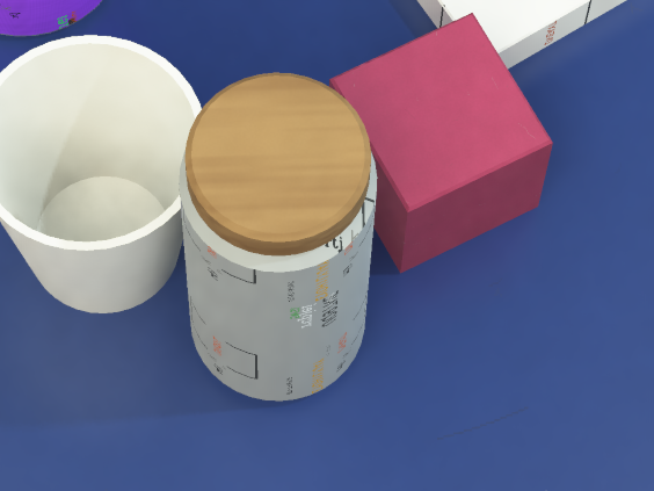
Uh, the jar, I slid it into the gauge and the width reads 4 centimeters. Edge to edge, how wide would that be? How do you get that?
Actual size ≈ 4.0 cm (as stated)
No estimate is needed, so the answer is 4.0 cm.
